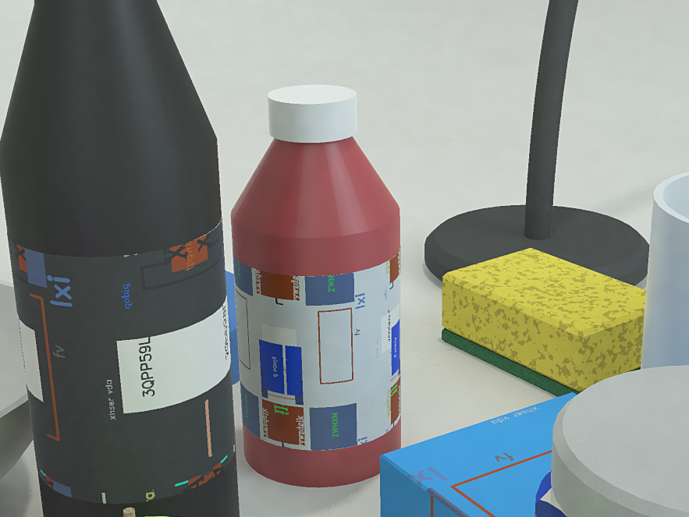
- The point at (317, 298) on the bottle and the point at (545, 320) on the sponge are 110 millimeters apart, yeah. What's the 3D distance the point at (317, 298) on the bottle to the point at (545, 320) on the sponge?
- 110 millimeters
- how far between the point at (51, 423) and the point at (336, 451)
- 103 millimeters
